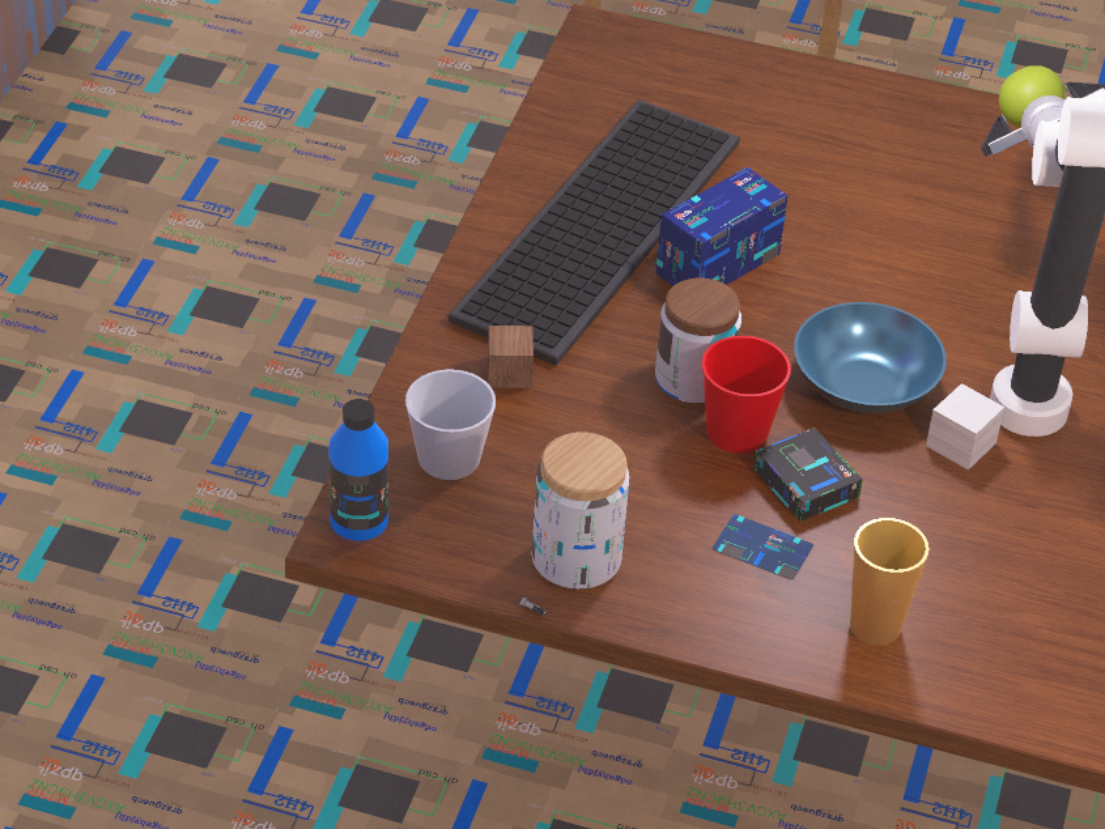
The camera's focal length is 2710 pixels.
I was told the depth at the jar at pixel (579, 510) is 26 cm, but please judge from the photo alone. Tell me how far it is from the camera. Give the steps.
Actual size ≈ 15.2 cm
Opposite edges: (575, 588), (585, 432)
Apparent size = √((585 - 575)² + (588 - 432)²) = 156 px
Distance from the camera = focal length · actual size / apparent size = 2710 · 15.2 / 156 = 264.1 cm
